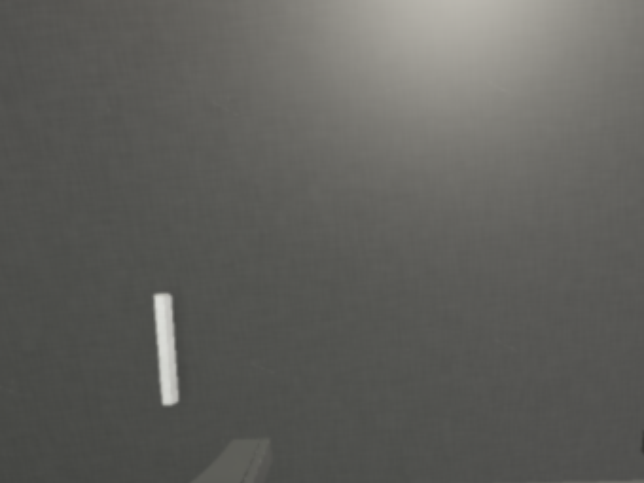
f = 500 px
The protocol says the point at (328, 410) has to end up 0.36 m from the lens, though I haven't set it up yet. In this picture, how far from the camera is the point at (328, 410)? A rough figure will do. Approximately 0.32 m.
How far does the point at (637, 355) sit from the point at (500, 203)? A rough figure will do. 0.14 m
